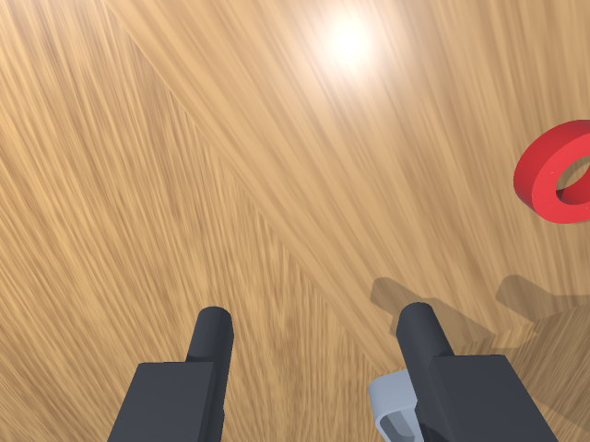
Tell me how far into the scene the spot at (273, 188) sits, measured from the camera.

213 millimeters.

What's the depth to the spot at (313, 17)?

165 millimeters.

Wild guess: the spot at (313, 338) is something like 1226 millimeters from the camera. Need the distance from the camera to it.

288 millimeters.

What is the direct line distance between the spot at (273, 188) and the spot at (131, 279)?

130 millimeters.

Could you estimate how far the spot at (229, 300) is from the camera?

264 millimeters.

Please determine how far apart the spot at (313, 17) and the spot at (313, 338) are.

233 millimeters.

